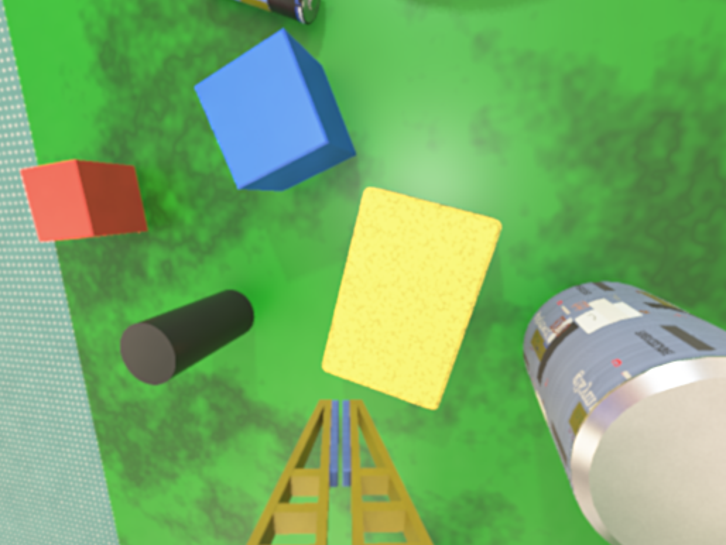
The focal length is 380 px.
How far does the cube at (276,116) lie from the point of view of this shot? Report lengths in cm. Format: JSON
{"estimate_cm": 17.9}
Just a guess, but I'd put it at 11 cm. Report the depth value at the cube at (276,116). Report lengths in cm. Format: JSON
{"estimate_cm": 17.9}
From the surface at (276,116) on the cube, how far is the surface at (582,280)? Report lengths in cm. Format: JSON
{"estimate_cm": 17.5}
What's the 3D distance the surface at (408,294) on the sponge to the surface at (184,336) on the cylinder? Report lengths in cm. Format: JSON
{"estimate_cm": 11.7}
